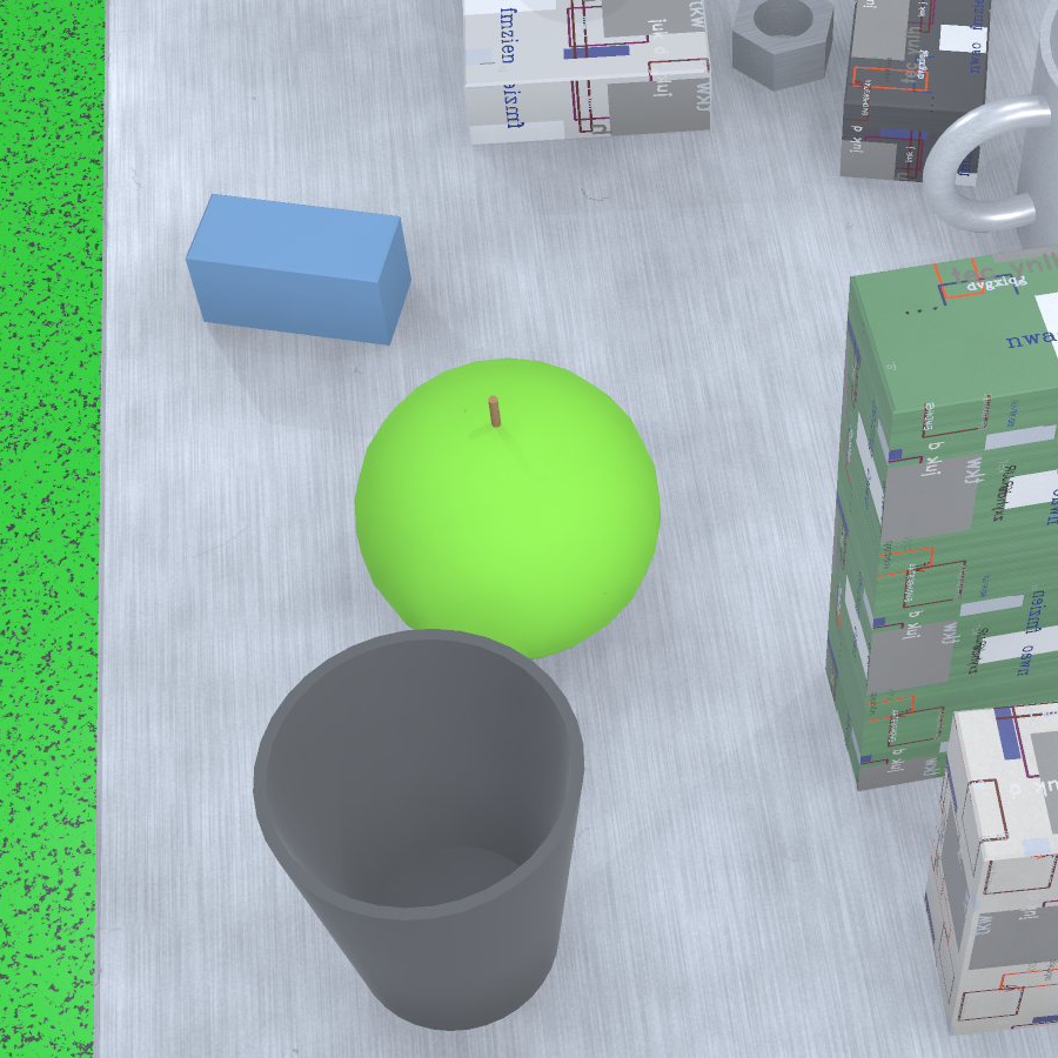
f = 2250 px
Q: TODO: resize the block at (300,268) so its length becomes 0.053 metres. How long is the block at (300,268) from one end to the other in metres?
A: 0.069 metres
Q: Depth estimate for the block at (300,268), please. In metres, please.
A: 0.684 metres
